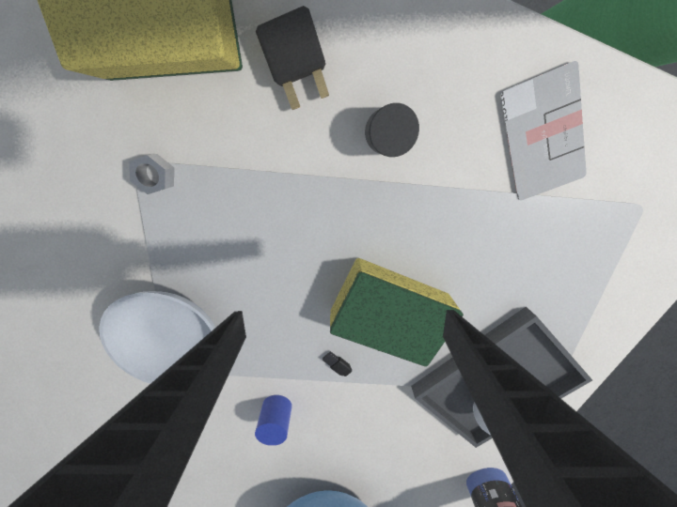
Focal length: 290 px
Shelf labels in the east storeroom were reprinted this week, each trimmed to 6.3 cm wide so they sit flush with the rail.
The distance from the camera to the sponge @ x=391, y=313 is 23.9 cm.
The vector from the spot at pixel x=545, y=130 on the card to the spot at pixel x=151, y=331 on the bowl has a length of 38.4 cm.
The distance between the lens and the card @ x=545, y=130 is 21.8 cm.
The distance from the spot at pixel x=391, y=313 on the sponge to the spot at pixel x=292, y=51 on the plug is 20.1 cm.
